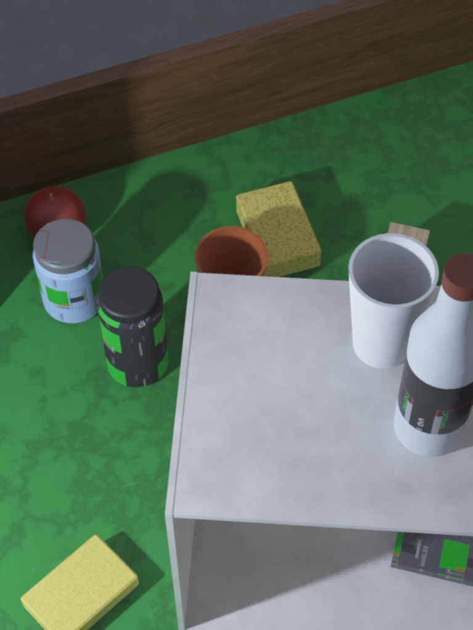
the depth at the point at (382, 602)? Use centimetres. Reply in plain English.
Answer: In camera coordinates, the point at (382, 602) has a depth of 137.5 centimeters.
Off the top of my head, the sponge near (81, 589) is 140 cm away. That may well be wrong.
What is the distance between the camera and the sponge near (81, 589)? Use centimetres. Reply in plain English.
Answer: The range from the camera to the sponge near (81, 589) is 136.1 centimeters.
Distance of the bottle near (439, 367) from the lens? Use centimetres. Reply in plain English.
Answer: The camera sees the bottle near (439, 367) at a depth of 104 centimeters.
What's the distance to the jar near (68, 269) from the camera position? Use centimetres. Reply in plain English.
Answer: Measured from the camera, the jar near (68, 269) is 146.7 centimeters away.
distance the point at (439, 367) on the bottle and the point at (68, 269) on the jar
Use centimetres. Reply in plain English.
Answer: Taking depth into account, the point at (439, 367) on the bottle and the point at (68, 269) on the jar are 54.5 centimeters apart.
